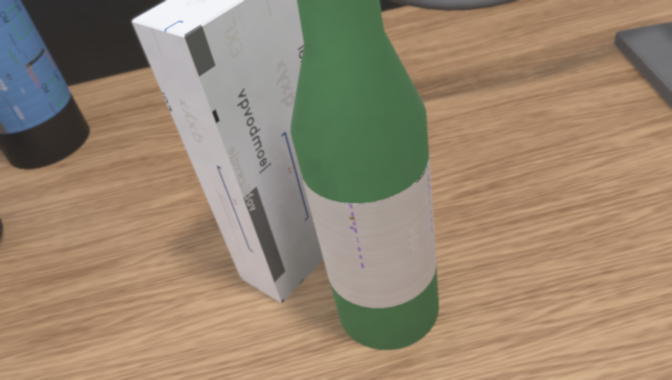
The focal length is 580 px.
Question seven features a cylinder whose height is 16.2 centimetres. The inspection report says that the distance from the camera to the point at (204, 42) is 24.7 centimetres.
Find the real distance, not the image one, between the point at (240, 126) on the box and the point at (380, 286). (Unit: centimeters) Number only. 10.4
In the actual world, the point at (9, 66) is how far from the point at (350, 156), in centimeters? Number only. 35.3
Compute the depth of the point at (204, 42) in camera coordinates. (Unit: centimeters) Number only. 24.7
